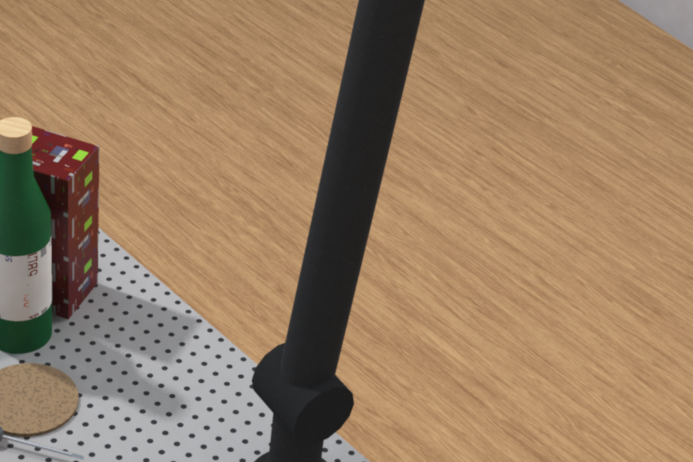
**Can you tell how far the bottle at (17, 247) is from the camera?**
1.41 meters.

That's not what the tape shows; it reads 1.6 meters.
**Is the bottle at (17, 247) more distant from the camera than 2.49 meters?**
No.

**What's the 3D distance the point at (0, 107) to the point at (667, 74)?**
1.69 meters.

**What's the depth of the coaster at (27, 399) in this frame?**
1.63 meters.

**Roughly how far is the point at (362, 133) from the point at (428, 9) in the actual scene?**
3.1 meters.

